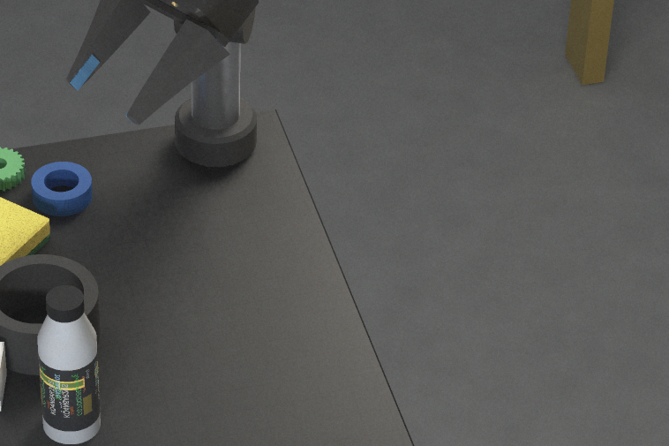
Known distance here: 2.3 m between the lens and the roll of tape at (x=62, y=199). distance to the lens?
2.3 m
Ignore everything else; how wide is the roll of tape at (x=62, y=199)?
0.05 m
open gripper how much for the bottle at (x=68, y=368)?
0.05 m
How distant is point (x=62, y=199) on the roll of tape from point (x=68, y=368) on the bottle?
0.3 m
